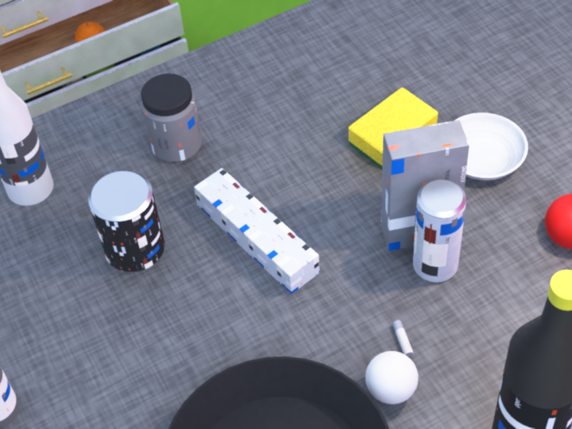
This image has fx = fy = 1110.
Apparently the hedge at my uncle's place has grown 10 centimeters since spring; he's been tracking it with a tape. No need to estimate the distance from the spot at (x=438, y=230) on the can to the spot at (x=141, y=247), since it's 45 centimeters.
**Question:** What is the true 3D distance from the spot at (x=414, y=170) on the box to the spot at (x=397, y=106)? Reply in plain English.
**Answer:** 29.5 centimeters

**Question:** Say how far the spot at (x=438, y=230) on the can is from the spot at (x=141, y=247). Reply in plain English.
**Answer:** That's given as 45 centimeters.

